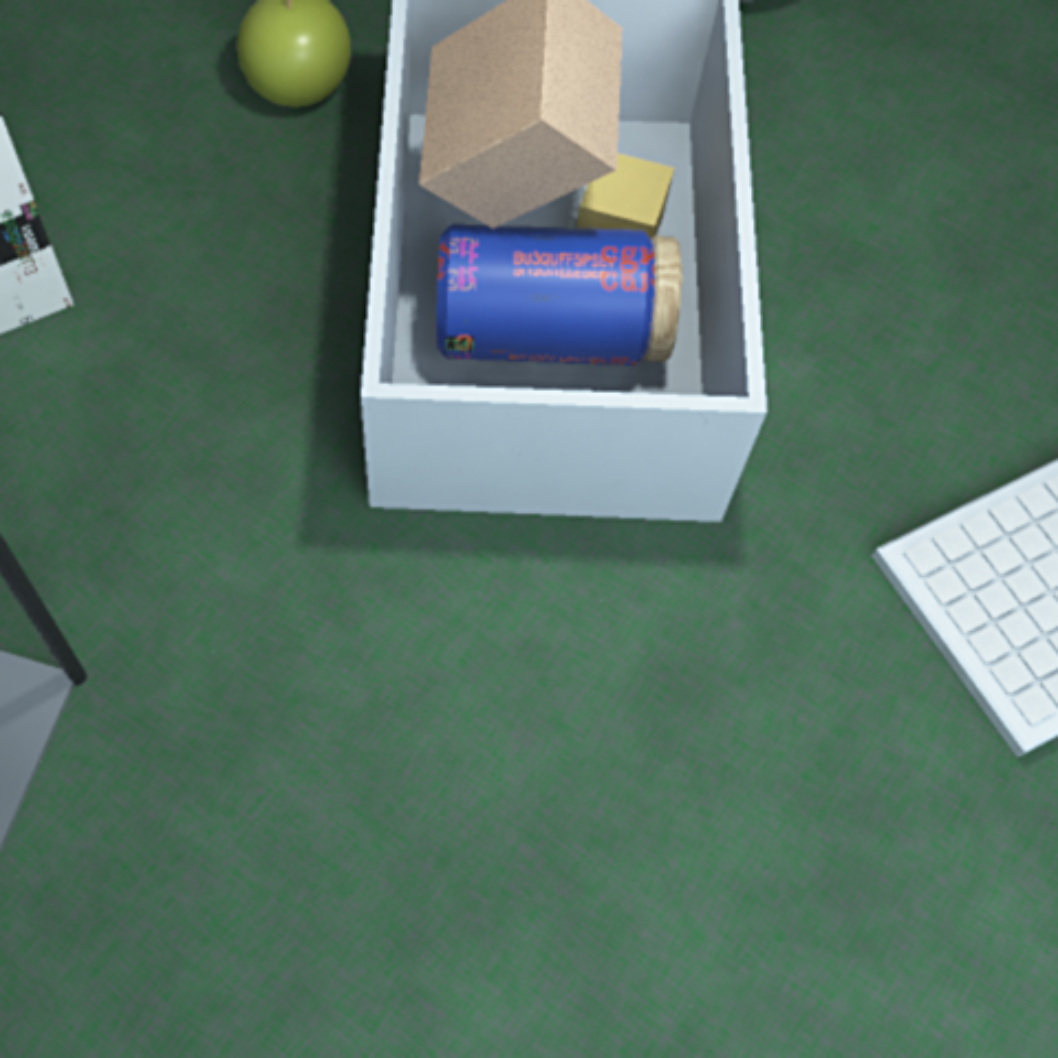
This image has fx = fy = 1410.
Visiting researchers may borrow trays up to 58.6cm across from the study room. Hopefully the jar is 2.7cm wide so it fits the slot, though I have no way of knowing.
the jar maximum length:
13.5cm
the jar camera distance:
78.3cm
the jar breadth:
7.5cm
